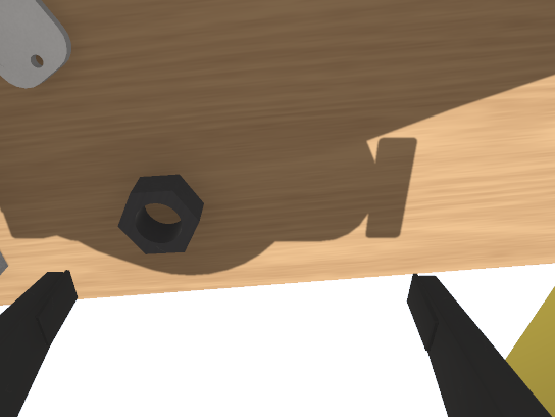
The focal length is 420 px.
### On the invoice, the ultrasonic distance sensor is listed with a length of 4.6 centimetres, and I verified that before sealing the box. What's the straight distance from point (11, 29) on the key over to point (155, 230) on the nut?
Estimated: 7.9 centimetres.

